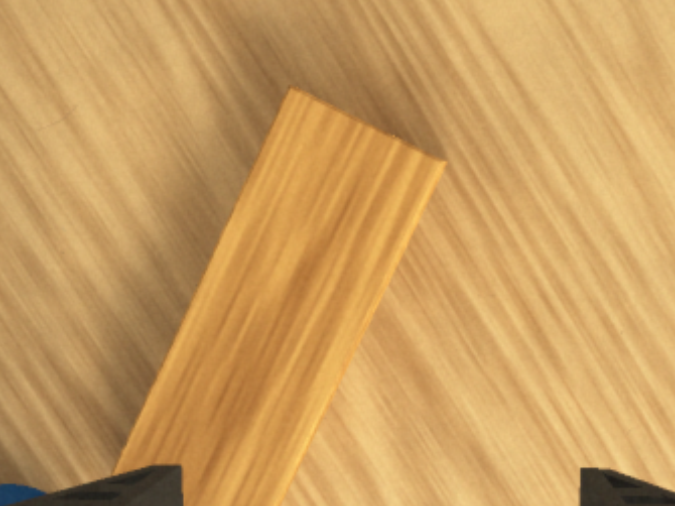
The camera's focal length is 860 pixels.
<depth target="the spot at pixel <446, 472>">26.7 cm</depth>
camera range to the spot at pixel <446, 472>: 26.7 cm
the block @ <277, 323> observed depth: 24.6 cm
